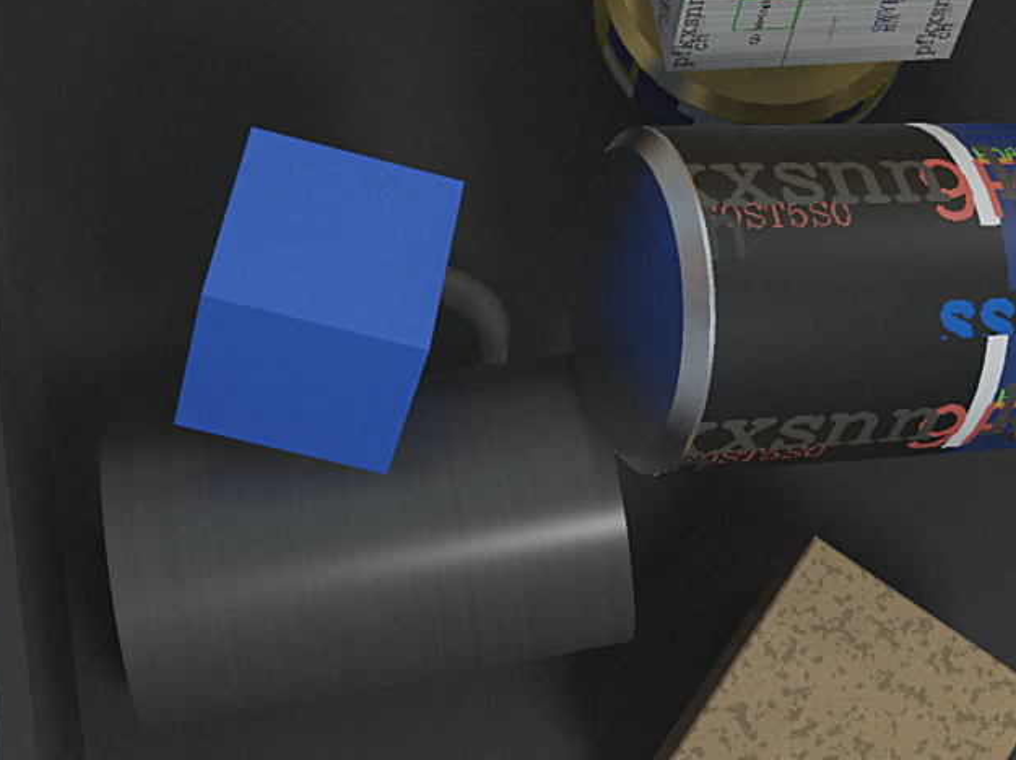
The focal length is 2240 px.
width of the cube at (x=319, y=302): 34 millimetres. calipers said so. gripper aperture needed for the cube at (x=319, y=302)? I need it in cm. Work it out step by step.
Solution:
Real span ≈ 3.4 cm (from the question)
There's nothing to calculate: the width is 3.4 cm.
